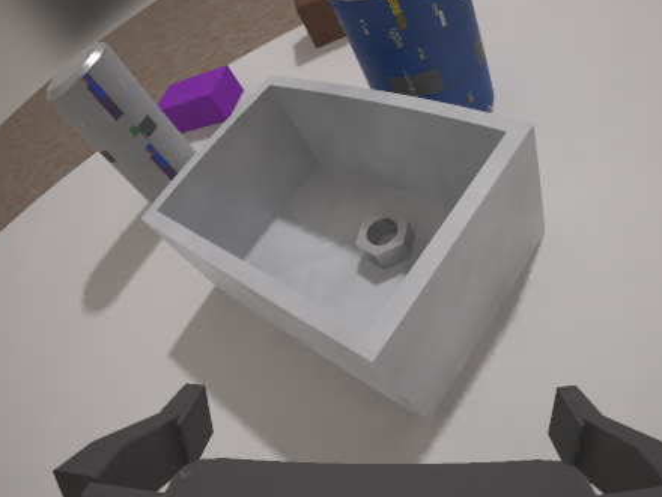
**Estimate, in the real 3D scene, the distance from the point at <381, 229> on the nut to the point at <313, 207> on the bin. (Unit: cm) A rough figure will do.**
Roughly 6 cm in a straight line.

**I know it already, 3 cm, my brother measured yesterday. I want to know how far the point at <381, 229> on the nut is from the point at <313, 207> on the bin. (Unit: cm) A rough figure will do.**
Straight line: 3 cm.

